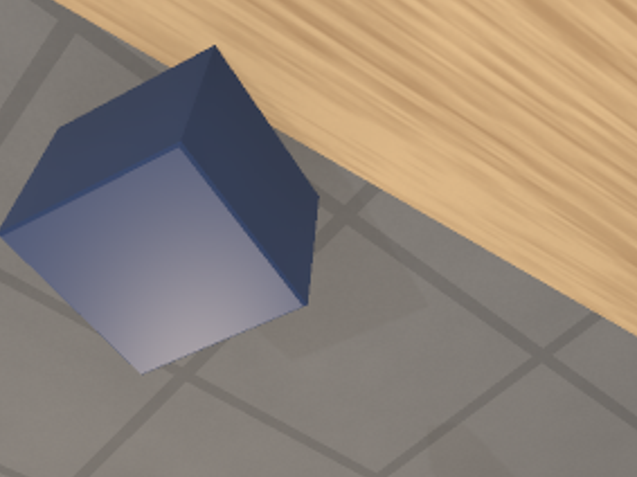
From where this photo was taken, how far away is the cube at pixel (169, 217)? approx. 126 millimeters
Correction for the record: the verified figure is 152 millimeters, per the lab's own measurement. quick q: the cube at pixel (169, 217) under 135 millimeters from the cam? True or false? false
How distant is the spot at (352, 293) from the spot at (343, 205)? approx. 25 millimeters
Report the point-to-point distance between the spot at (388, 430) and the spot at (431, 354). approx. 32 millimeters
